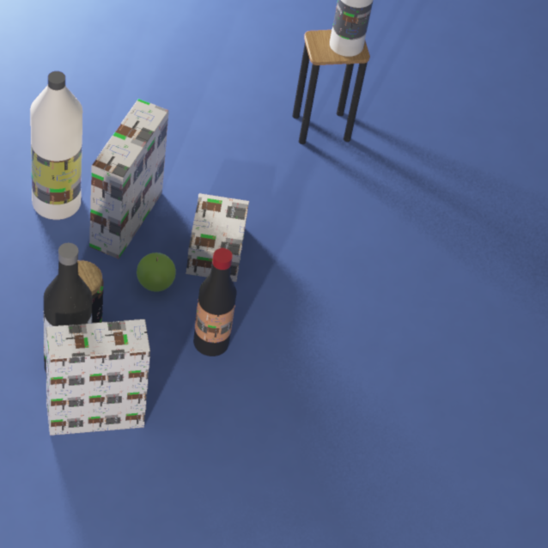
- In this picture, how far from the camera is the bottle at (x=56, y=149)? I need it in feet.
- ~8.5 feet
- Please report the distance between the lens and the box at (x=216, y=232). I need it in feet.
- ~8.6 feet
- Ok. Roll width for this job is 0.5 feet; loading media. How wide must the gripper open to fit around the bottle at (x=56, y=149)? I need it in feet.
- ~0.3 feet
